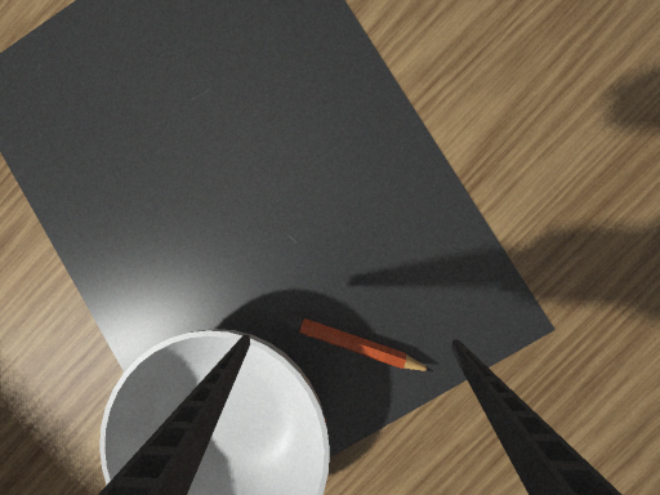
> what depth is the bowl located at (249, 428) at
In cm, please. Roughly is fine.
17
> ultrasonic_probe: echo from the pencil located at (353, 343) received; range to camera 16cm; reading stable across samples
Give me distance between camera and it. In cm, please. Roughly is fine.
16
